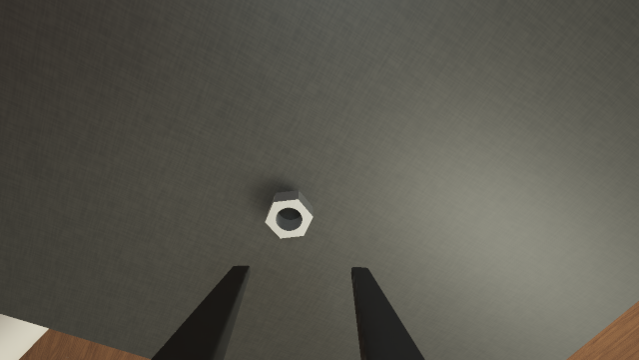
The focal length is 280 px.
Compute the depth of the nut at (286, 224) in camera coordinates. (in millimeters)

228mm.

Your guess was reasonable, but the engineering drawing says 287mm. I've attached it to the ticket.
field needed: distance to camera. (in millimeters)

287mm.

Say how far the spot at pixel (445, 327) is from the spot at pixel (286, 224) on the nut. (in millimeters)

259mm.

